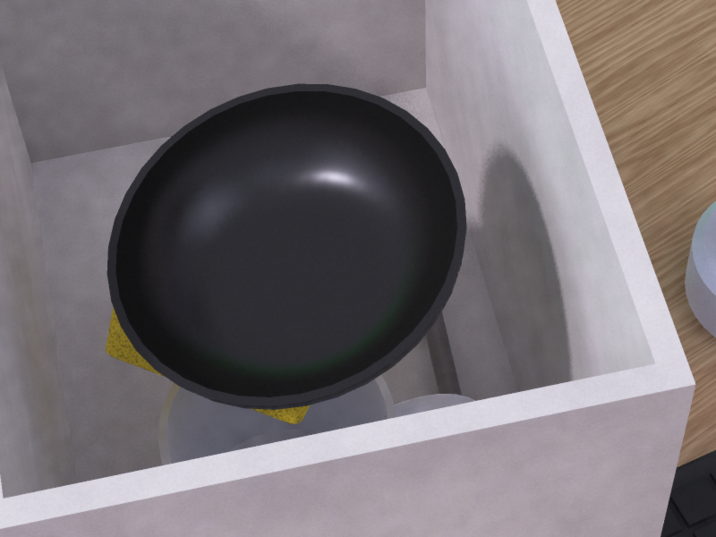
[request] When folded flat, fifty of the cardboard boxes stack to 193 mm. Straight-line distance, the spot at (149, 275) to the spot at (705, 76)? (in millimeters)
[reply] 337 mm.
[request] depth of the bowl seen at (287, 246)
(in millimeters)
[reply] 630 mm.
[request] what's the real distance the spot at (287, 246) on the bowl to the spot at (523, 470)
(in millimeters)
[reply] 138 mm.
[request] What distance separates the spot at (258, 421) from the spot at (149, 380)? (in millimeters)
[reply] 57 mm.
